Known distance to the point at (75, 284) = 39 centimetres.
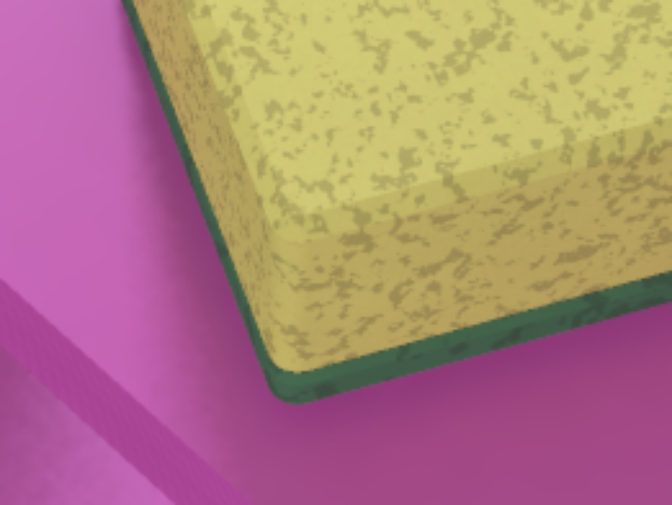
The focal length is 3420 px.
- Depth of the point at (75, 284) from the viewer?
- 39 centimetres
